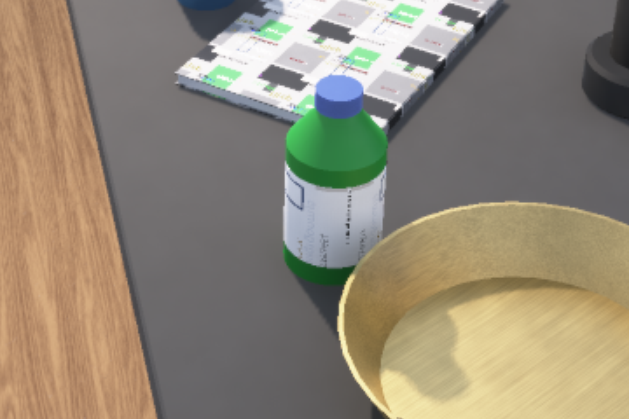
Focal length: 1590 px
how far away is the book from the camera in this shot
1274 mm.
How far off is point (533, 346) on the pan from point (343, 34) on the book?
372 mm.
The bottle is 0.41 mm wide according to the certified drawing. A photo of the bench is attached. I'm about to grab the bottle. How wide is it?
About 62 mm, going by the photo. Is 0.41 mm a typo?
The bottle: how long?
141 mm.
